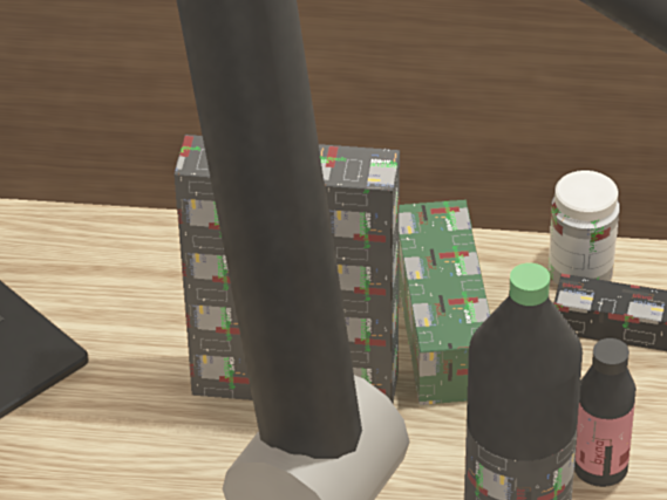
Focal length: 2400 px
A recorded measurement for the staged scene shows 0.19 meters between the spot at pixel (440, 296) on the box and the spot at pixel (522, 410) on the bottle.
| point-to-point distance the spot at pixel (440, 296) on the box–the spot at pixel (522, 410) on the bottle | 0.19 meters |
